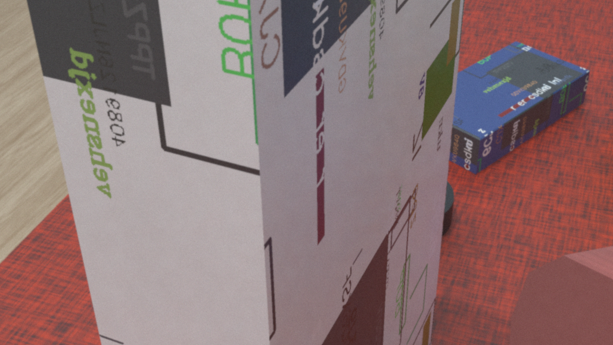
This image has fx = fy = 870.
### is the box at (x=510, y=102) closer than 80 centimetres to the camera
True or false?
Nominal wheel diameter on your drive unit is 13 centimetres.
True

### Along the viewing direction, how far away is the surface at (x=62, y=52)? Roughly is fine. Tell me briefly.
The surface at (x=62, y=52) is at a depth of 21 centimetres.

